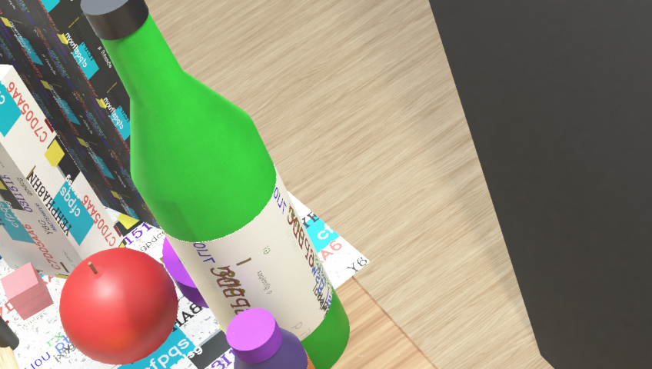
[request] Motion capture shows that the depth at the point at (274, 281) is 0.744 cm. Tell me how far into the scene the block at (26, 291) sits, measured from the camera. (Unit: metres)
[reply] 0.913 m
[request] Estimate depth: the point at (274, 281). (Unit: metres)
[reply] I think there's been a mix-up: it looks like 0.744 m, not 0.744 cm.
